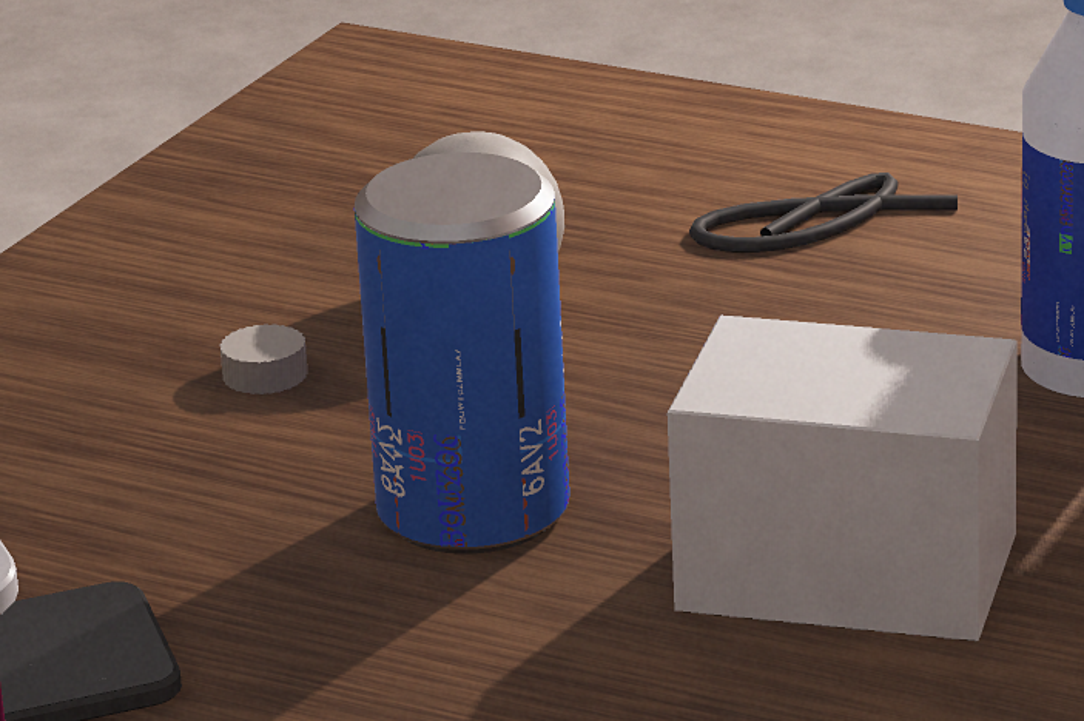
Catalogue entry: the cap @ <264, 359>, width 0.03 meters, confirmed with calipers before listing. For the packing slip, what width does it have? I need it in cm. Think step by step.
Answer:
Physical span: about 3.0 cm (your figure)
No estimate is needed, so the answer is 3.0 cm.
